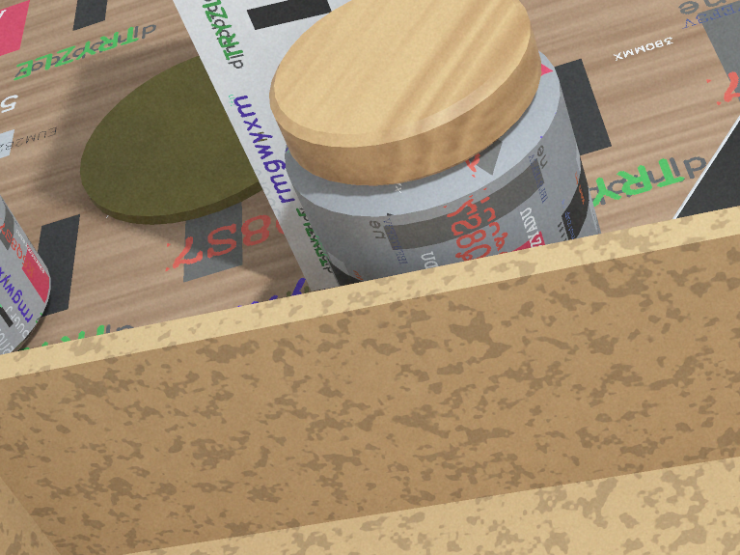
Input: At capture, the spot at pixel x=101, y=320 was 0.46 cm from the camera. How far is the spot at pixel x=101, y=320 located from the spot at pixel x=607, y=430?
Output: 0.193m
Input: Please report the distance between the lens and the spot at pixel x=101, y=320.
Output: 0.46 cm can't be right. It looks like about 0.464m.
